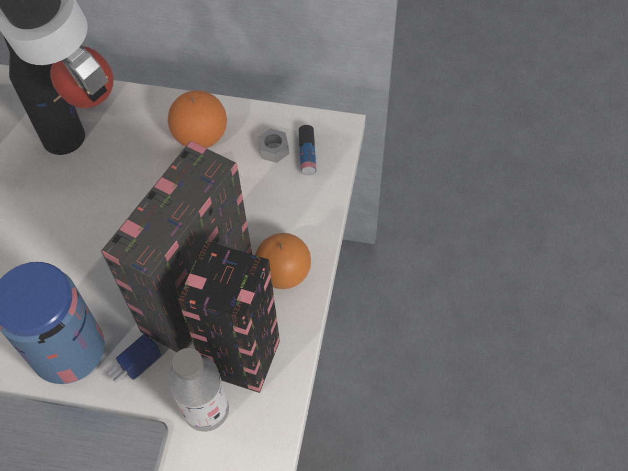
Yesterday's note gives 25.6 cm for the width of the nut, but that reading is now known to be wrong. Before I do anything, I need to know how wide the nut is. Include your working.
Distance from the camera ≈ 112.7 cm
Endpoints: (259, 148), (287, 142)
Apparent size = √((287 - 259)² + (148 - 142)²) = 29 px
Focal length ≈ 830 px
Physical size = distance from the camera × apparent size / focal length = 112.7 × 29 / 830 = 3.9 cm
